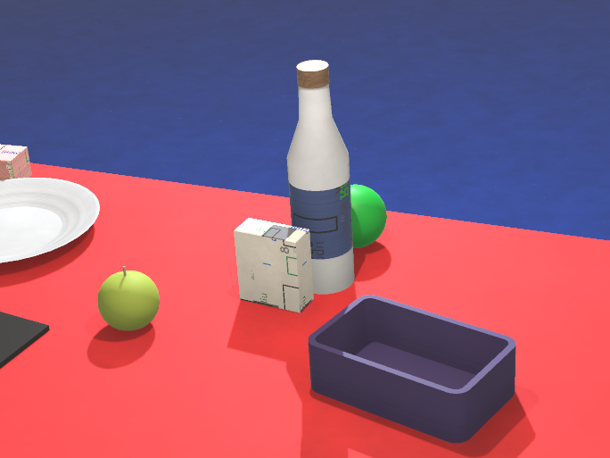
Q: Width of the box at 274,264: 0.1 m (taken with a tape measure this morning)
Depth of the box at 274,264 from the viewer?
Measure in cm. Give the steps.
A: Physical span = 10.0 cm (as stated)
Opposite edges: (237, 267), (310, 263)
Span in the image = √((310 - 237)² + (267 - 263)²) = 73 px
Focal length ≈ 1340 px
Distance = focal length × physical span / span in the image = 1340 × 10.0 / 73 = 183.6 cm
